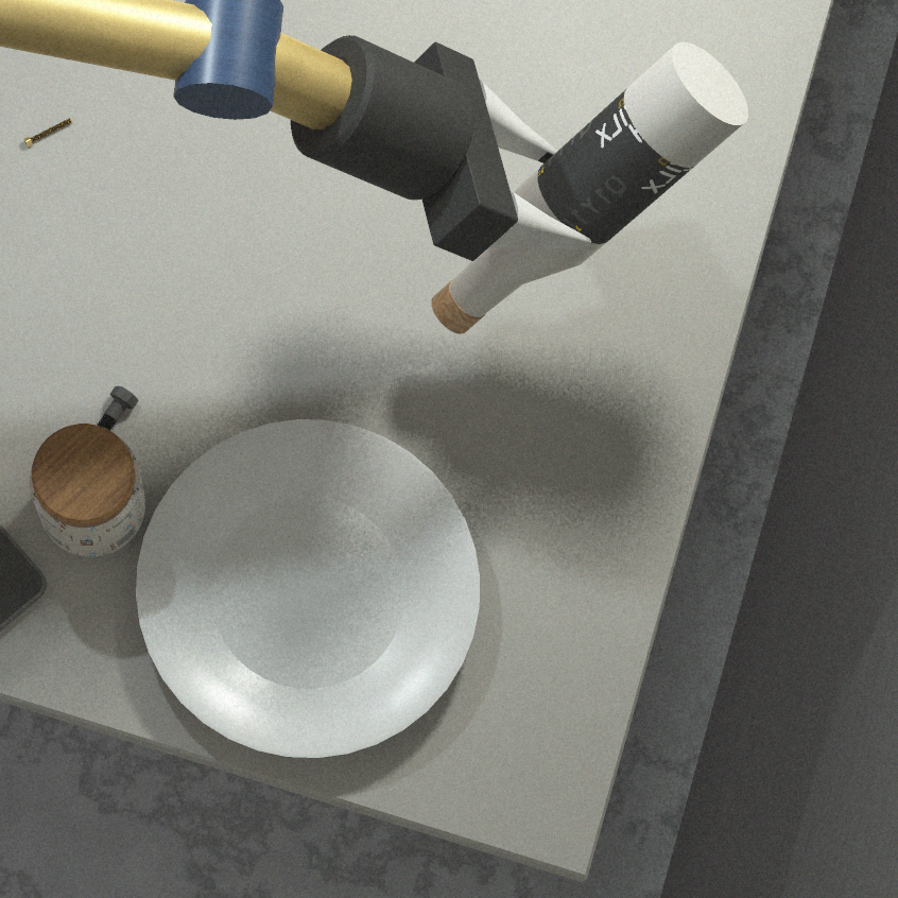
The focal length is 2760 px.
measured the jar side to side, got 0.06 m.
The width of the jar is 0.06 m.
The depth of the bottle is 1.48 m.
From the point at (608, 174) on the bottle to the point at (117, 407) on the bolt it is 0.33 m.
